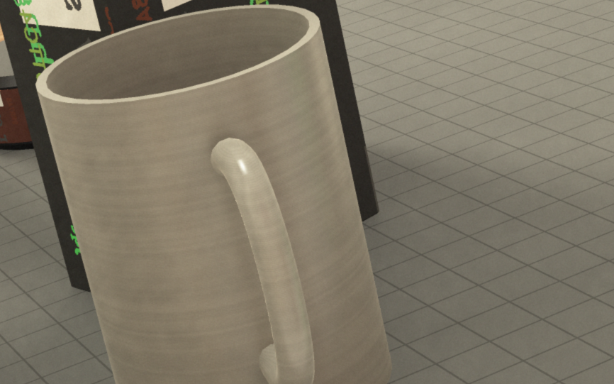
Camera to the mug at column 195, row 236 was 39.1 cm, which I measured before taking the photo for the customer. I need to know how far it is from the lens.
39.1 cm

